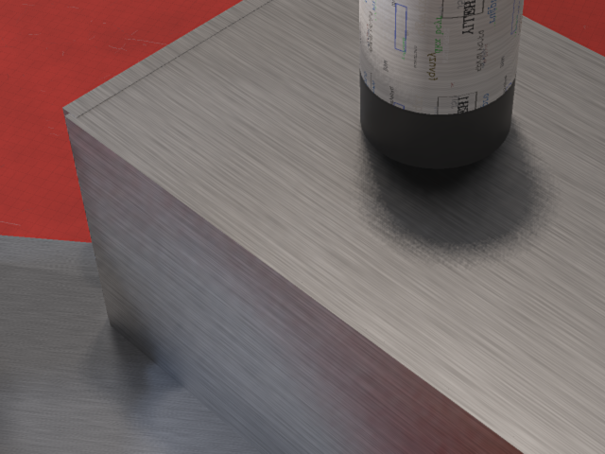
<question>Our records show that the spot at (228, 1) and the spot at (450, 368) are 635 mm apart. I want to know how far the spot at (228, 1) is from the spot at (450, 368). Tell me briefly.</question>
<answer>From what you told me, 635 mm.</answer>
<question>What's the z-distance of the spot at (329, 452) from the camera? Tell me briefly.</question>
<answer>The camera is 754 mm from the spot at (329, 452).</answer>
